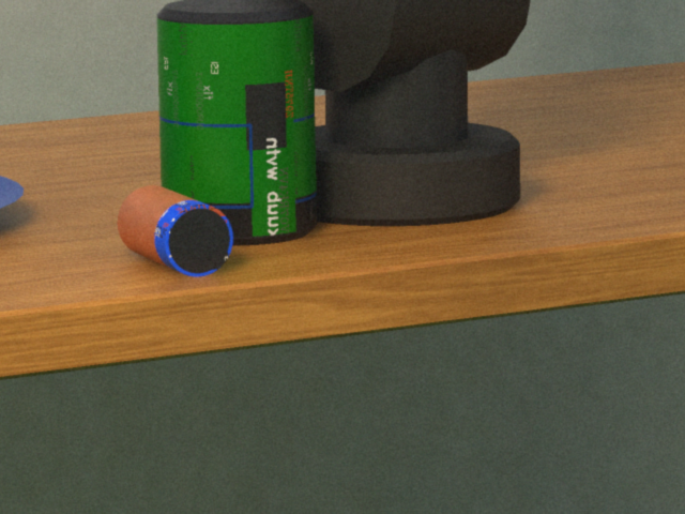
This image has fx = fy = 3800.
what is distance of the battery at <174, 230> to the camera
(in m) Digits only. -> 1.7
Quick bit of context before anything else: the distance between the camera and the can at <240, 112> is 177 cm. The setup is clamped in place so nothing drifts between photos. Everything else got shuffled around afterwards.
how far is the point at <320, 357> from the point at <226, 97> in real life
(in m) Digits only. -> 0.77
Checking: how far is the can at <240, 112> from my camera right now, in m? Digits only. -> 1.77
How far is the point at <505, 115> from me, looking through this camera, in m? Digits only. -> 2.19
